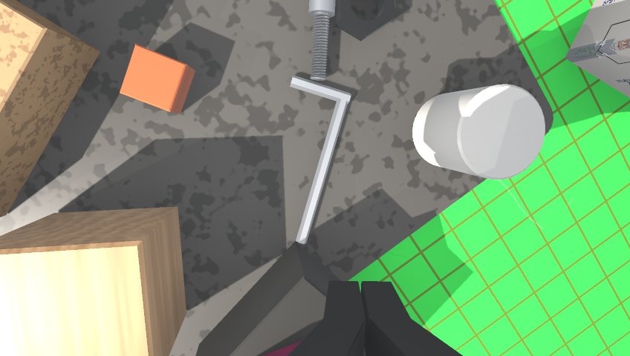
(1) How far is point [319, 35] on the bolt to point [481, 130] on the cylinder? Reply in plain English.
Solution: ~0.08 m
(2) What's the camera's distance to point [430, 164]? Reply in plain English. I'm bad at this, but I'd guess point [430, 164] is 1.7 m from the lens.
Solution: I'd say 0.2 m.
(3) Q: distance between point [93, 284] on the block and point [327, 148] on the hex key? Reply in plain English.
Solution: I'd say 0.11 m.
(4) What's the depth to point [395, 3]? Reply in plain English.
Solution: 0.18 m.
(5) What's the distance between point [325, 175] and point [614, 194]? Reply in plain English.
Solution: Looks like 0.18 m.
